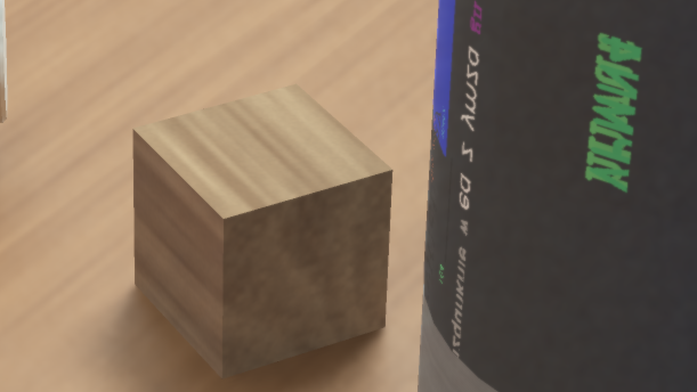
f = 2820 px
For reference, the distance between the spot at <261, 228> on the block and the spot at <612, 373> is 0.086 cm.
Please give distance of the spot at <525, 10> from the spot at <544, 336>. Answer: 0.044 meters
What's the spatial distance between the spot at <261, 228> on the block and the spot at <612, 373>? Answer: About 0.086 meters, going by the photo. Is 0.086 cm a typo?
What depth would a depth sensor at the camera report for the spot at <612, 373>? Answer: 0.349 meters
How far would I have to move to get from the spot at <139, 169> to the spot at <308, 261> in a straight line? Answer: 0.031 meters
